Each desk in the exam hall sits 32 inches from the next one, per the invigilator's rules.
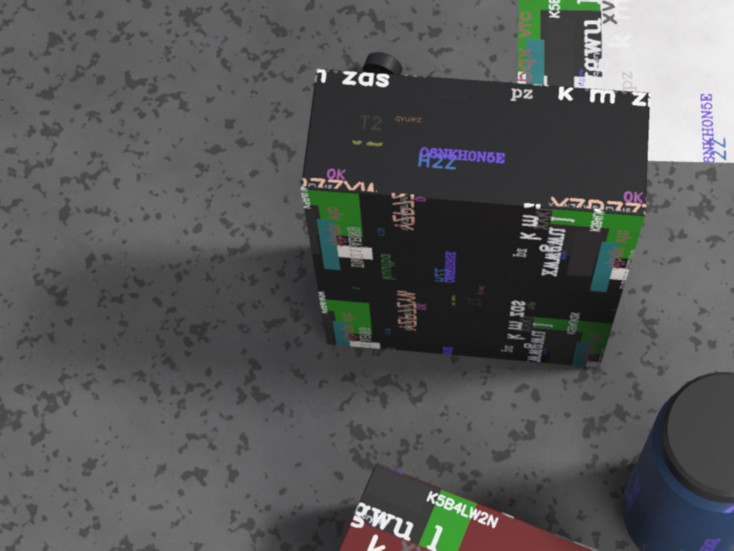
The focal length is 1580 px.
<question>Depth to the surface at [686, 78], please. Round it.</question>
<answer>That's 38 inches.</answer>
